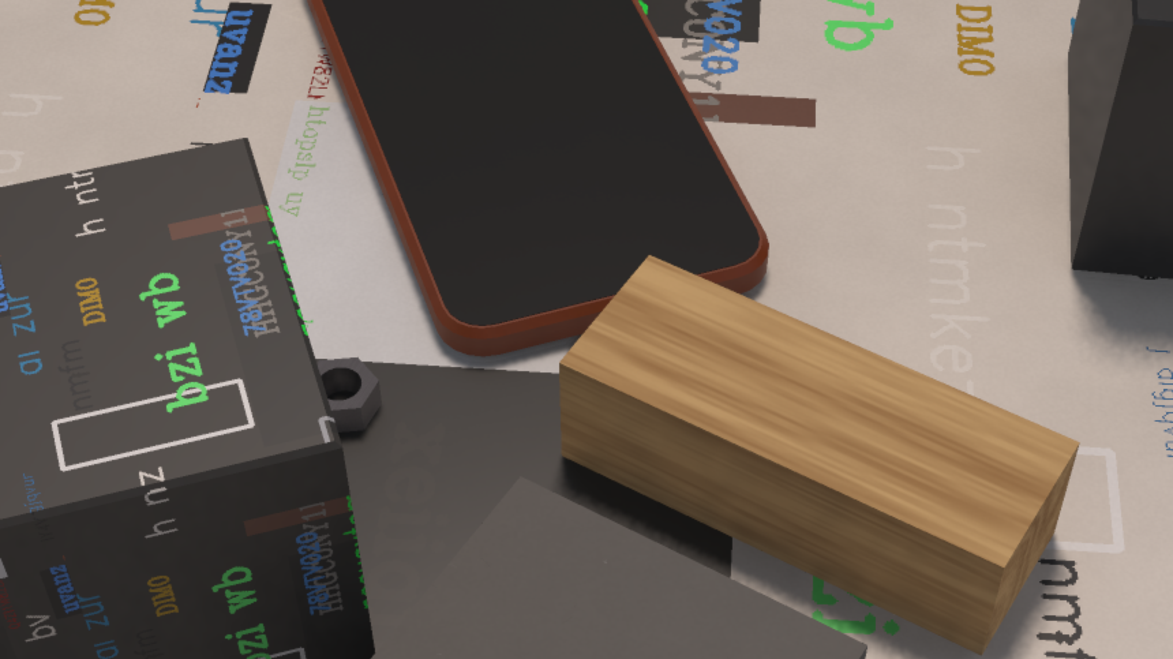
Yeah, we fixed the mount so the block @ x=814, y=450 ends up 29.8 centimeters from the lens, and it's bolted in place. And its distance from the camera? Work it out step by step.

Depth ≈ 29.8 cm (from the question)
No estimate is needed, so the answer is 29.8 cm.
